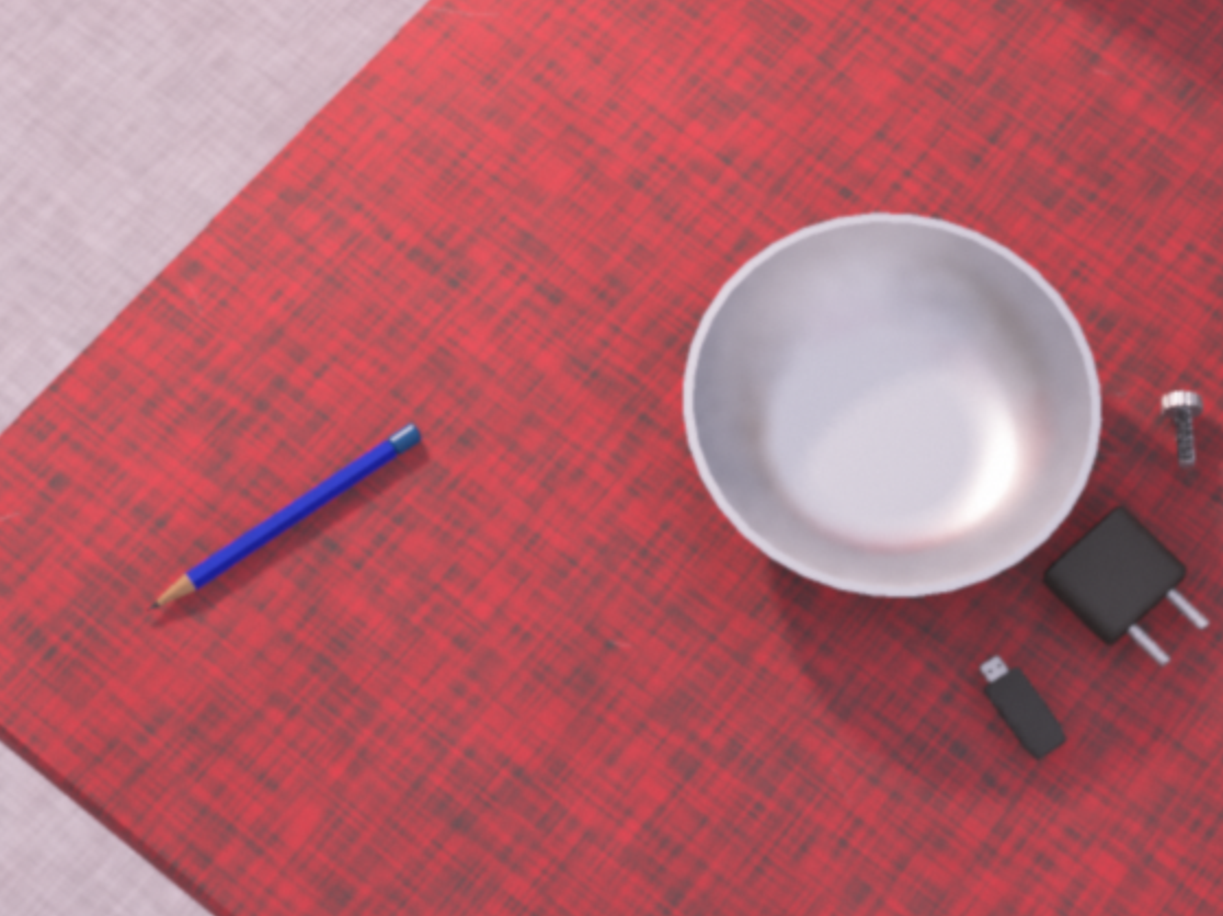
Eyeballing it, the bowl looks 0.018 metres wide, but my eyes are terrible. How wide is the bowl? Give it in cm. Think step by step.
Depth ≈ 92.0 cm
Opposite edges: (684, 405), (1099, 405)
Span in the image = 1099 − 684 = 415 px
Focal length ≈ 2740 px
Physical span = depth × span in the image / focal length = 92.0 × 415 / 2740 = 13.9 cm
